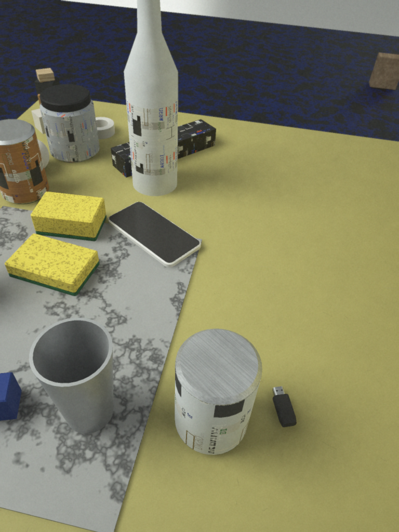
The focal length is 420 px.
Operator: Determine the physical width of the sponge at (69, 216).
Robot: 2.6 inches
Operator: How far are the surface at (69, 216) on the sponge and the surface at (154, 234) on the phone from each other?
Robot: 4.8 inches
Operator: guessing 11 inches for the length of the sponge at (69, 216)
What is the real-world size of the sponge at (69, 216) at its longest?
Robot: 4 inches
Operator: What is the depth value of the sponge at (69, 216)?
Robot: 23.3 inches
